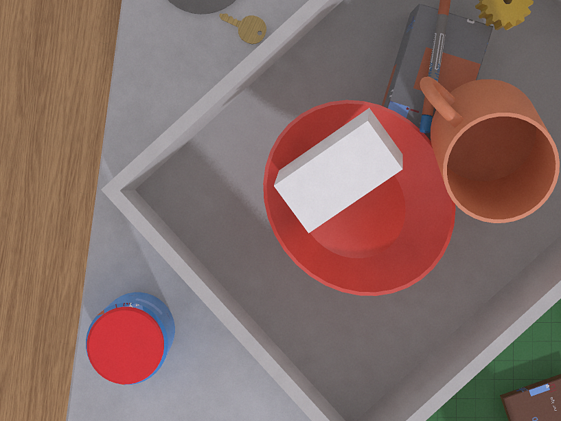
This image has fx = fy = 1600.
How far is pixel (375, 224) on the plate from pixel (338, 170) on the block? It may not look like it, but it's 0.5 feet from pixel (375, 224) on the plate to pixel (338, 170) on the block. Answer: 0.5 feet
